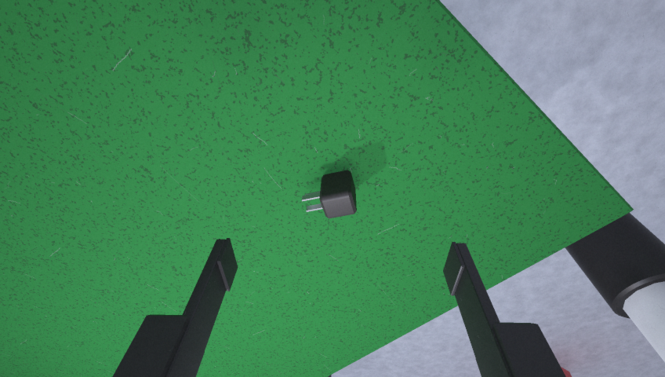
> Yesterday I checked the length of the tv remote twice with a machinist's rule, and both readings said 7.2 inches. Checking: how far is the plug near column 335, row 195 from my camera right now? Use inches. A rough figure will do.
~10 inches
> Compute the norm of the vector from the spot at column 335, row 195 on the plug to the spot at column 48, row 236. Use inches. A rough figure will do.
~13 inches
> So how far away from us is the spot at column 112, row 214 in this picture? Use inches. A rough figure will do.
~13 inches
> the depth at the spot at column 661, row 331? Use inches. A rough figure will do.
~13 inches
